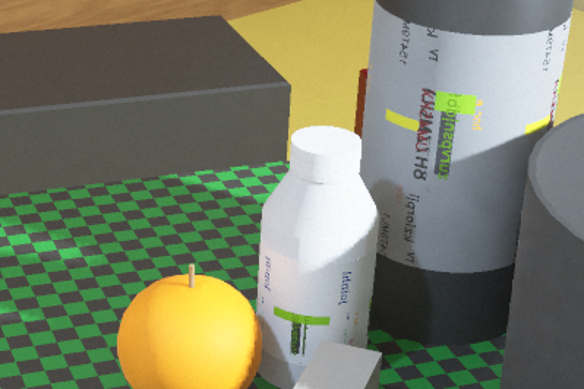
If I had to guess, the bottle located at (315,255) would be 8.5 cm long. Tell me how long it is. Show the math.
Distance from the camera: about 62.3 cm
Edge pixels: (309, 360), (327, 127)
Apparent size = sqrt((327 - 309)^2 + (360 - 127)^2) = 234 px
Focal length: about 1430 px
Actual size = distance from the camera * apparent size / focal length = 62.3 * 234 / 1430 = 10.2 cm
